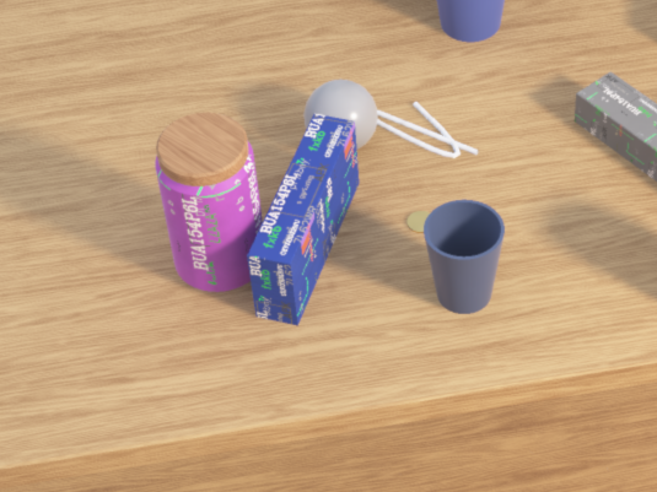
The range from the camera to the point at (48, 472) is 138 cm.
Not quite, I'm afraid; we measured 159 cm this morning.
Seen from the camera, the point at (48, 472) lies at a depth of 159 cm.
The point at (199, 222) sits 162 cm from the camera.
